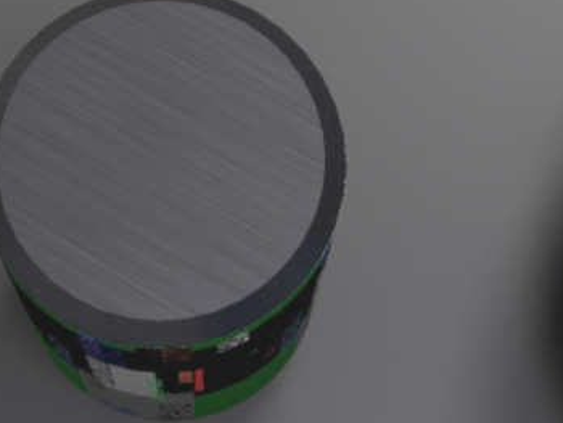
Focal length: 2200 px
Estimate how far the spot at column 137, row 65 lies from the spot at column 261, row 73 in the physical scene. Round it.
Roughly 2 centimetres.
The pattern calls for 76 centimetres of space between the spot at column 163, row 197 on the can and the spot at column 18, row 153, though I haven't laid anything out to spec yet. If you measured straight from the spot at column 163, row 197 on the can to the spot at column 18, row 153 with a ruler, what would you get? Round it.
3 centimetres or so.
